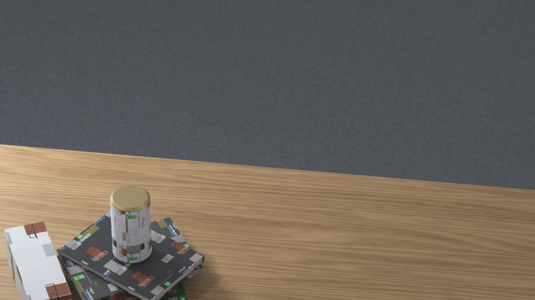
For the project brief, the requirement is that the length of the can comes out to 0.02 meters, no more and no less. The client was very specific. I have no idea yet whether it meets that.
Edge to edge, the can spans 0.06 meters.
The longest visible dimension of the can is 0.13 meters.
